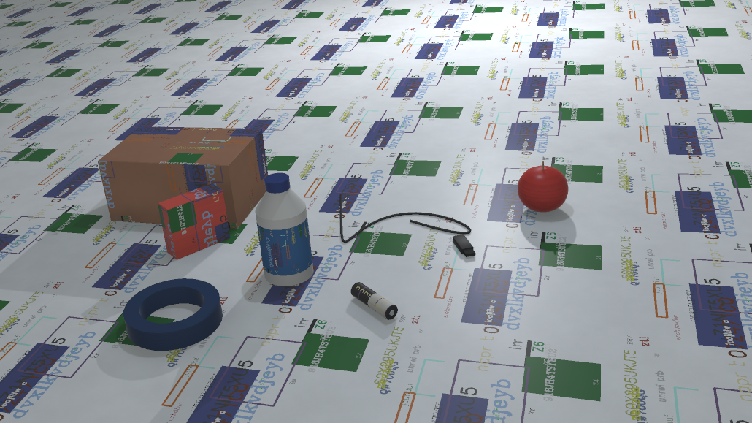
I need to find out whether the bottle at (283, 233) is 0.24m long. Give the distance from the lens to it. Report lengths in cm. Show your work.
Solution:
True span ≈ 14.0 cm
Edge pixels: (276, 173), (290, 285)
Apparent span = √((290 - 276)² + (285 - 173)²) = 113 px
Focal length ≈ 840 px
Distance = focal length · true span / apparent span = 840 · 14.0 / 113 = 104.1 cm
